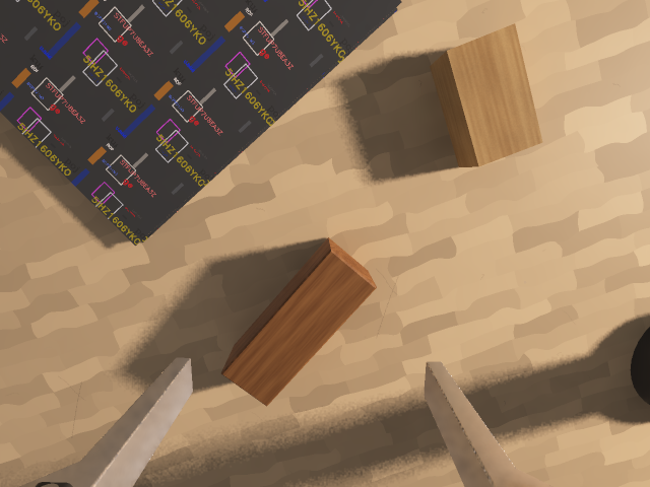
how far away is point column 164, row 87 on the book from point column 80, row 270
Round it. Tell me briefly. Straight line: 13 centimeters.
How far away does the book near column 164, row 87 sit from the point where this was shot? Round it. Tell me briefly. About 19 centimeters.
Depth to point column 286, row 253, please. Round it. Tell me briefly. I'd estimate 23 centimeters.
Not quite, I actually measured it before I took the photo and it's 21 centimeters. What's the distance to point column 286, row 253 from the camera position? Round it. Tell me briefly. The depth is 21 centimeters.
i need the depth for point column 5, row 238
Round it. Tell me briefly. It's 20 centimeters away.
